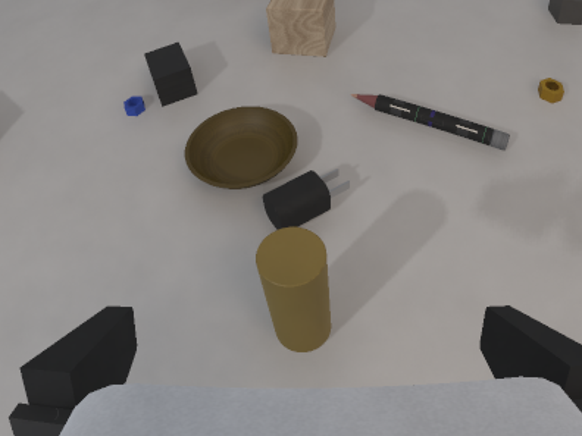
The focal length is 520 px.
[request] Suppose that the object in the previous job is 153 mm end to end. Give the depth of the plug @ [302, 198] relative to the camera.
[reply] 313 mm
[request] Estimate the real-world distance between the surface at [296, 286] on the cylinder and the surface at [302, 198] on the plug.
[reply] 101 mm
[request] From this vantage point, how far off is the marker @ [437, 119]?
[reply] 363 mm
